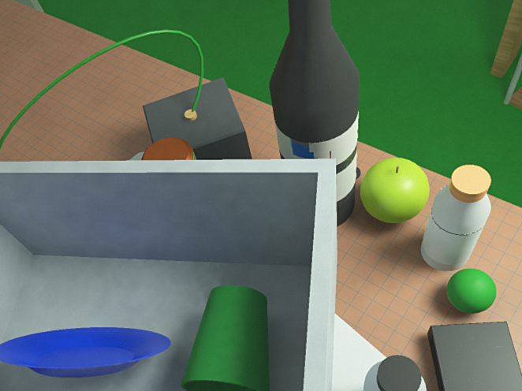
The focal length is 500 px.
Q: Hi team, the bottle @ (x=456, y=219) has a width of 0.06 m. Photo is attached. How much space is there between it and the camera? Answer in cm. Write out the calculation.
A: True size: about 6.0 cm (your figure)
Opposite edges: (432, 206), (482, 228)
Size in pixels = sqrt((482 - 432)^2 + (228 - 206)^2) = 55 px
Distance = focal length * true size / size in pixels = 500 * 6.0 / 55 = 54.5 cm
